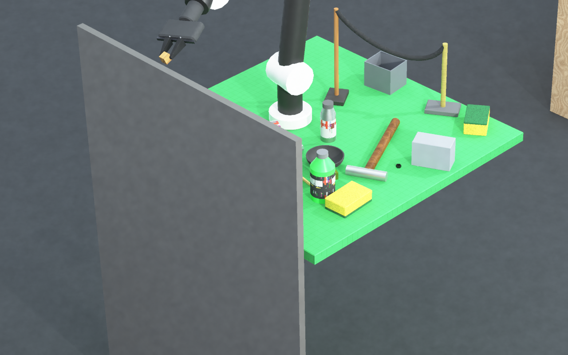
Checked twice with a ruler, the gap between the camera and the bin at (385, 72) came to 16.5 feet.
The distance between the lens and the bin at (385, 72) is 16.5 feet.
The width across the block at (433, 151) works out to 0.4 feet.
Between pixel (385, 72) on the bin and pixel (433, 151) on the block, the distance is 1.4 feet.
